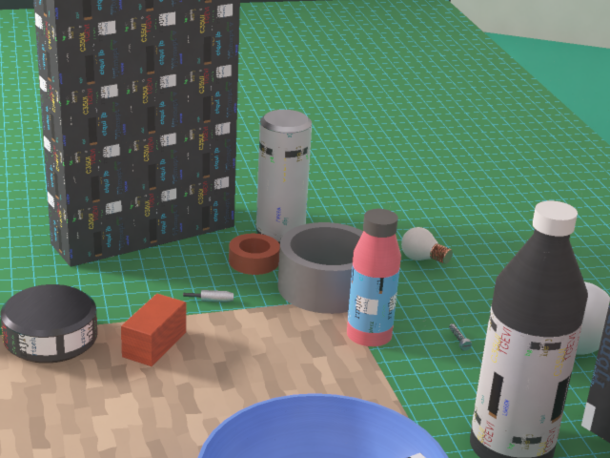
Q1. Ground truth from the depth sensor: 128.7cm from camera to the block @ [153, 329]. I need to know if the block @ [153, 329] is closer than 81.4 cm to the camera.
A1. no

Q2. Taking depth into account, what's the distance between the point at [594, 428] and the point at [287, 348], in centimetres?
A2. Straight line: 36.1 cm.

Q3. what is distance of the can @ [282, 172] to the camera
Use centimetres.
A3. The camera is 151.4 cm from the can @ [282, 172].

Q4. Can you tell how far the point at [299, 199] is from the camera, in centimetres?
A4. 154.4 cm.

